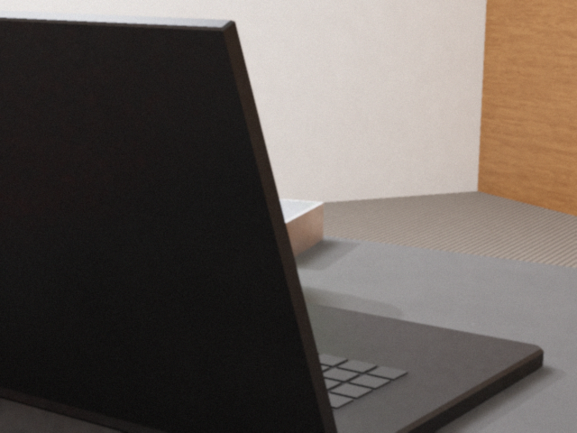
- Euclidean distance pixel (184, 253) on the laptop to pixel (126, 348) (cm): 8.1
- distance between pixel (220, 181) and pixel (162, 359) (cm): 11.8
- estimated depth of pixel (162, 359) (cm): 56.6
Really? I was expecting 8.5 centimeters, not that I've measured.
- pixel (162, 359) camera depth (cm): 56.6
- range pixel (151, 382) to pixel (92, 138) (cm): 13.1
